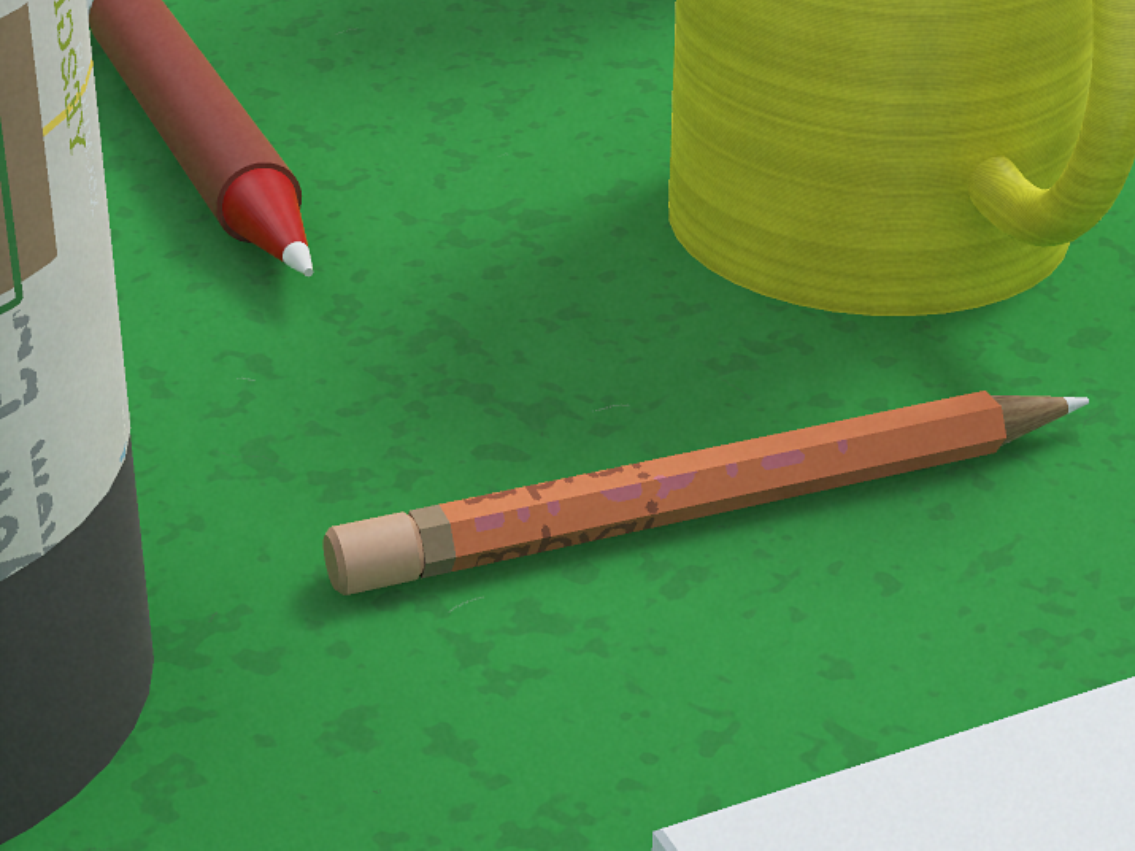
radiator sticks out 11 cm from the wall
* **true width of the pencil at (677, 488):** 1 cm
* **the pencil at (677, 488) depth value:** 36.7 cm
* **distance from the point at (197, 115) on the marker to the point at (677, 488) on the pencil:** 14.9 cm
